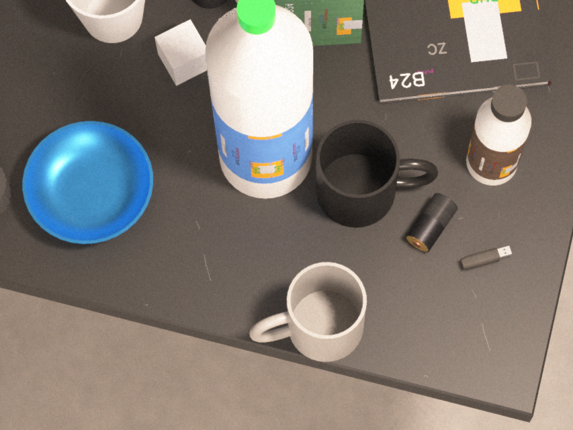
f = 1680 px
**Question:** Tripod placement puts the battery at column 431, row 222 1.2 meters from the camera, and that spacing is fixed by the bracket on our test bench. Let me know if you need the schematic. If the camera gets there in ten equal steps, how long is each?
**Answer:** 0.12 meters

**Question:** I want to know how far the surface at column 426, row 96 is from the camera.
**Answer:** About 1.25 meters

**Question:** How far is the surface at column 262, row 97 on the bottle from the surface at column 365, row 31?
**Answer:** About 0.24 meters

